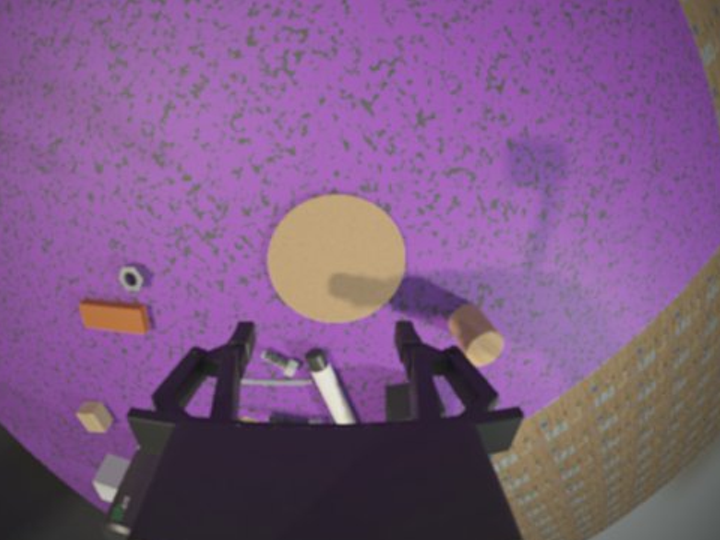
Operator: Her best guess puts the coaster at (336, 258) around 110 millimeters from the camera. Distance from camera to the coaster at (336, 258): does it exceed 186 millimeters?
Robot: Yes
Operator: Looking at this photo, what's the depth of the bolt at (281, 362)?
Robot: 278 millimeters
